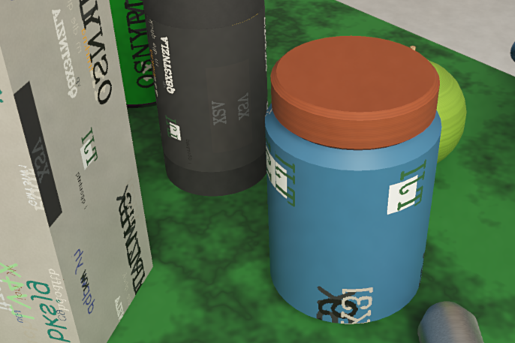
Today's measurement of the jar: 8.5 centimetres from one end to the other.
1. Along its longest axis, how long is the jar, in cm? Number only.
8.5
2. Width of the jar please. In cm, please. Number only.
4.7
